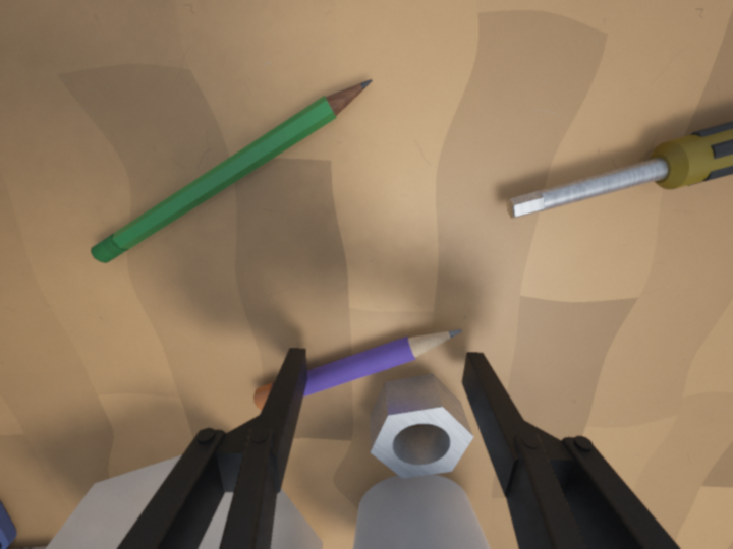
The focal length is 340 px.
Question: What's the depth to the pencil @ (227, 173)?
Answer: about 11.1 centimetres

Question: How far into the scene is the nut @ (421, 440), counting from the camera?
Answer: about 16 centimetres

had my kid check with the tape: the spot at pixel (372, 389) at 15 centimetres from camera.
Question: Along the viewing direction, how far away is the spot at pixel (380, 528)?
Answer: about 15.1 centimetres

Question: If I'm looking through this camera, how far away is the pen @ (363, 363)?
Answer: about 13.4 centimetres

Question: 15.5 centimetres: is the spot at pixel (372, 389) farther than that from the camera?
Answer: no

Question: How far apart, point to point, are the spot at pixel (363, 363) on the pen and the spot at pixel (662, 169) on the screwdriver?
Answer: about 11.7 centimetres

